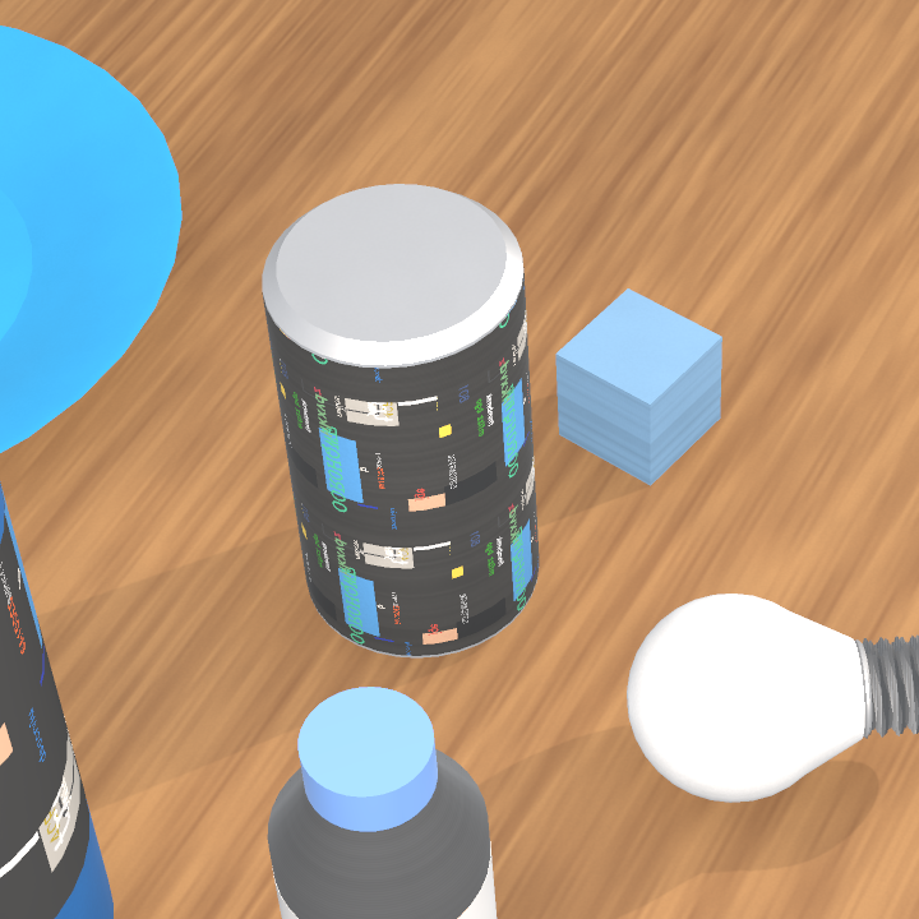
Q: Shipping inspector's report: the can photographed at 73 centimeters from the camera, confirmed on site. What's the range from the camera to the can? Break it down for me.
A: Depth ≈ 73.0 cm, as given
No estimate is needed, so the answer is 73.0 cm.
